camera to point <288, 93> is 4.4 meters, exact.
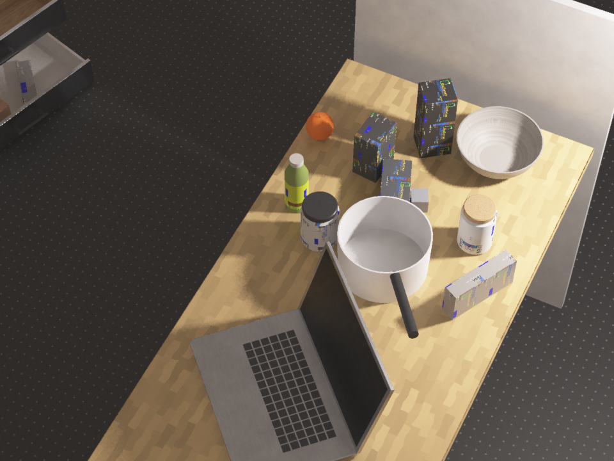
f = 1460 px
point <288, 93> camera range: 4.4 meters
